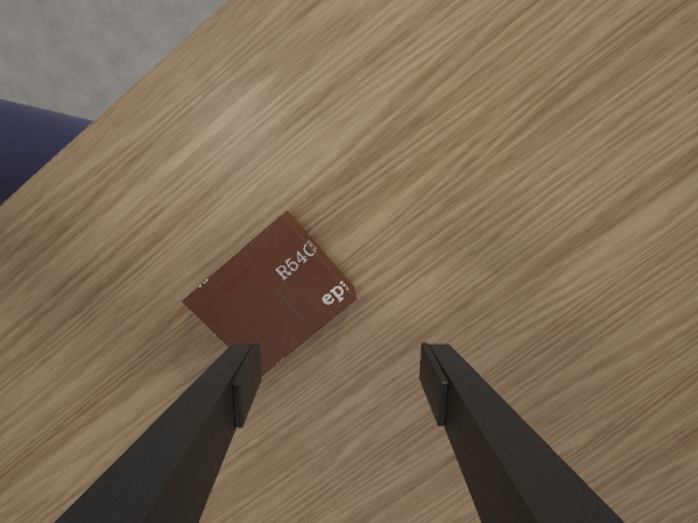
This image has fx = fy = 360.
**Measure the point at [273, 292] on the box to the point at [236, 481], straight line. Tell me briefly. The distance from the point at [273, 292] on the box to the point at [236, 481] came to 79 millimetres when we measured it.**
I get 79 millimetres.

